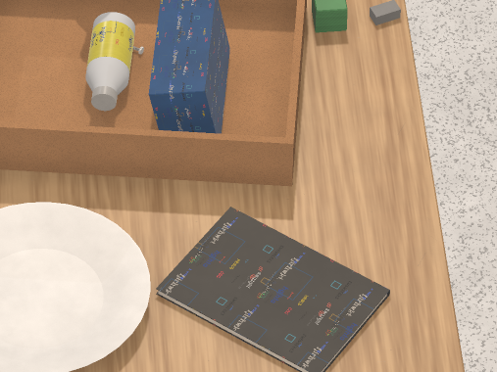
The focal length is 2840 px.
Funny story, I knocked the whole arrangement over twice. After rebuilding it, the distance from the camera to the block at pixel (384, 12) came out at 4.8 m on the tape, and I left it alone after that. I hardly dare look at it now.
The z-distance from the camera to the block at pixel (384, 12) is 4.8 m.
